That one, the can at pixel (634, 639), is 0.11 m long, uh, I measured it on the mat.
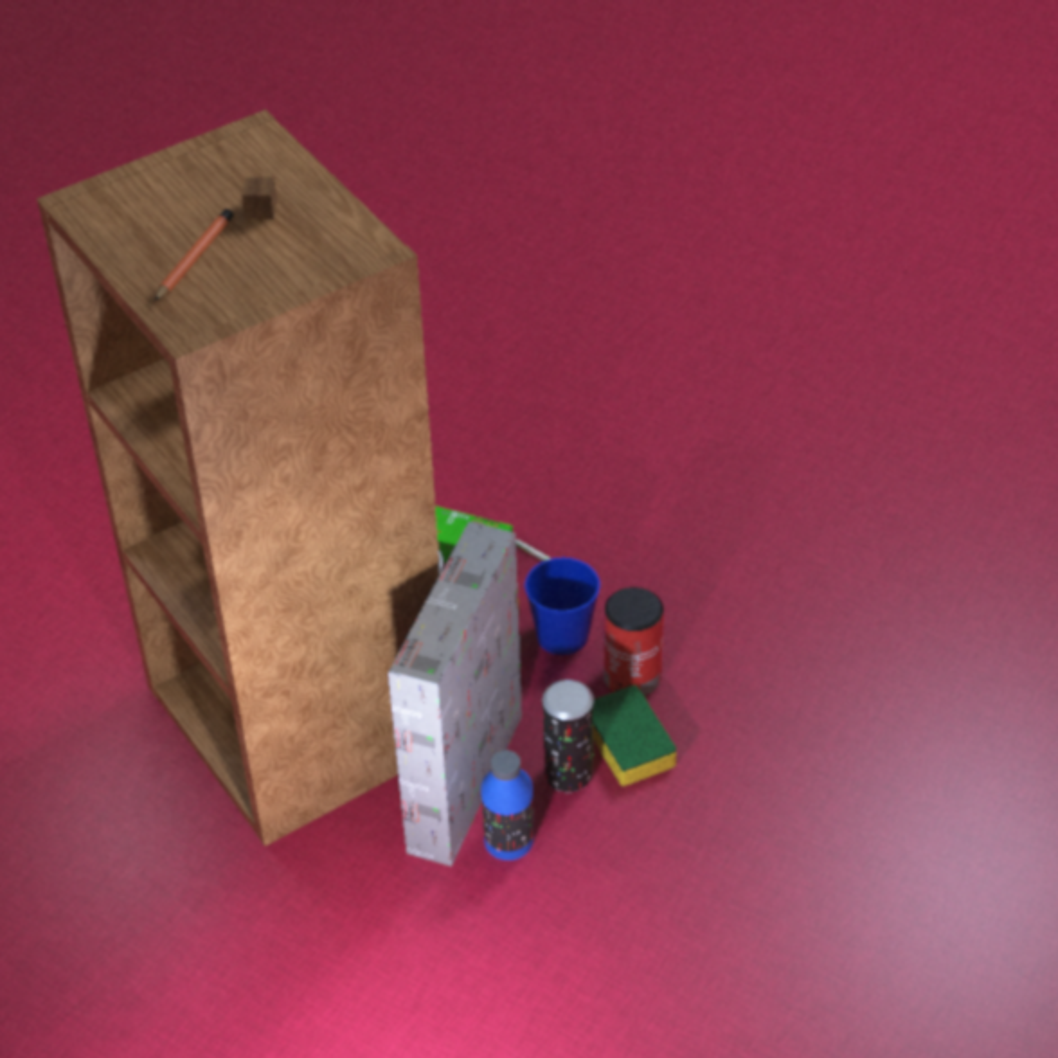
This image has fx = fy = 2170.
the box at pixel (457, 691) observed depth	2.12 m
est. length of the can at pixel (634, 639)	0.11 m
